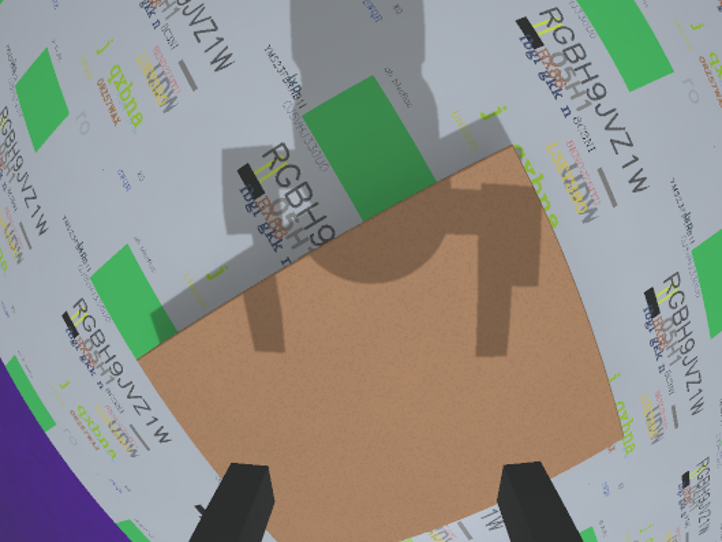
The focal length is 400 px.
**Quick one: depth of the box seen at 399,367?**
16.4 cm

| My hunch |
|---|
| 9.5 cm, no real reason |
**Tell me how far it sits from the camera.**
16.4 cm

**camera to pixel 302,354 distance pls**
16.7 cm

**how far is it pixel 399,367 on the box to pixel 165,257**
12.8 cm

